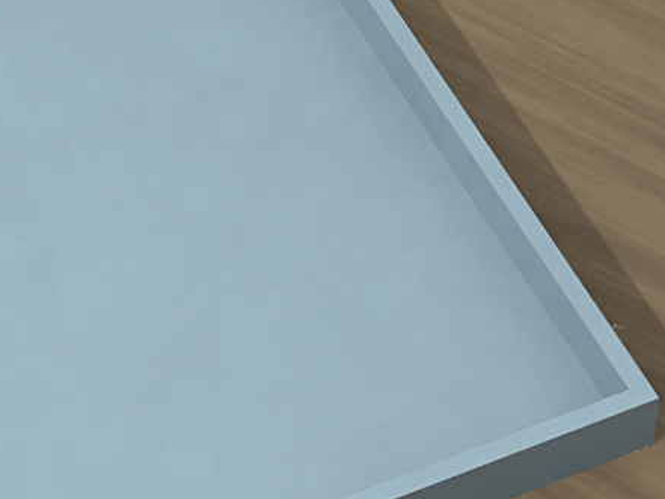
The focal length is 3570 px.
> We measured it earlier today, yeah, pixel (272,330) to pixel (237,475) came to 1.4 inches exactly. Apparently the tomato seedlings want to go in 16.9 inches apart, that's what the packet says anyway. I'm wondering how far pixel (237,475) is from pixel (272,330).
1.4 inches
